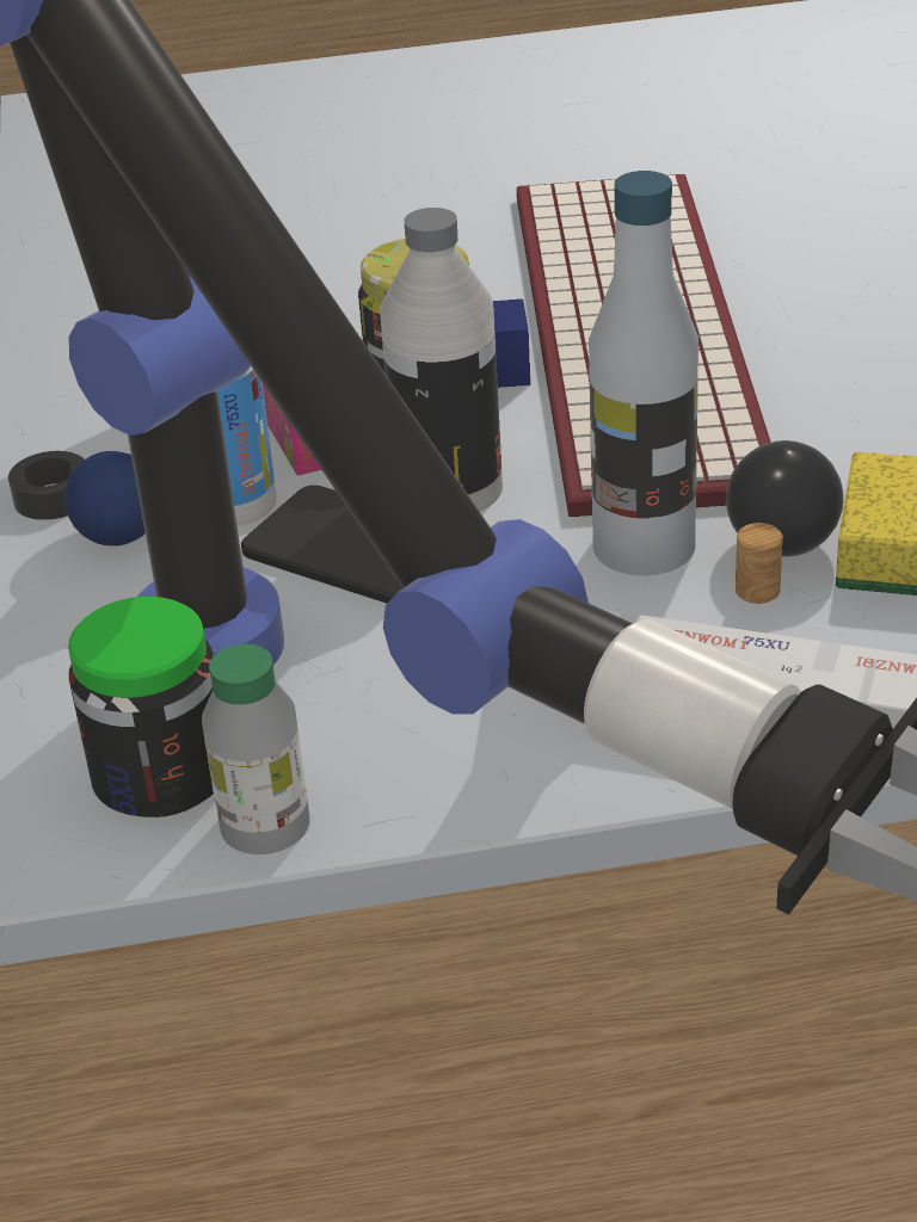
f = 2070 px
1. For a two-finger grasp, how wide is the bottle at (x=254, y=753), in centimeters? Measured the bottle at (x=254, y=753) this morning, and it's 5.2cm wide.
5.2cm.
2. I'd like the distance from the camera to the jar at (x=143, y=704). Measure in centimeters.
Roughly 118.1cm.
